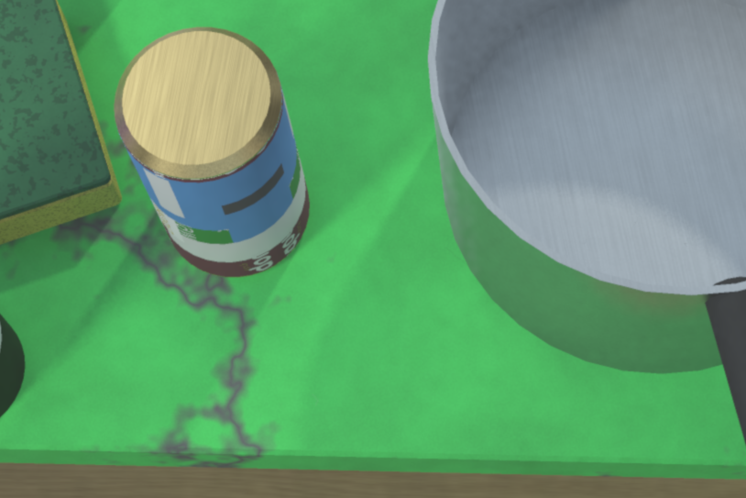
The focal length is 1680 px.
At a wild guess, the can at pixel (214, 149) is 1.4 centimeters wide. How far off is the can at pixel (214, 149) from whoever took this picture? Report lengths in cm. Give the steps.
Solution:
True span ~ 6.5 cm
Edge pixels: (144, 187), (289, 117)
Span in pixels = sqrt((289 - 144)**2 + (187 - 117)**2) = 161 px
Distance from the camera = focal length * true span / span in pixels = 1680 * 6.5 / 161 = 67.8 cm
